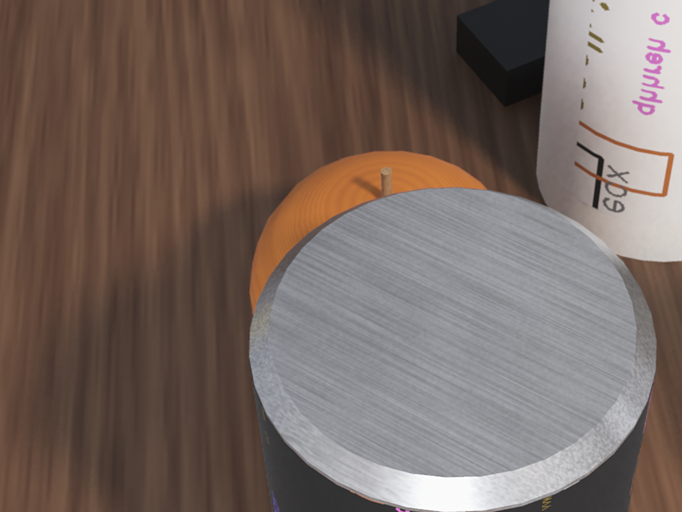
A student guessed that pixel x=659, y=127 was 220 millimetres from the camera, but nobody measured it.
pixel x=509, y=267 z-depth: 273 millimetres
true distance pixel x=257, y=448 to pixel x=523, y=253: 129 millimetres
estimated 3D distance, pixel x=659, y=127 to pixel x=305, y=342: 151 millimetres
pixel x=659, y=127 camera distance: 377 millimetres
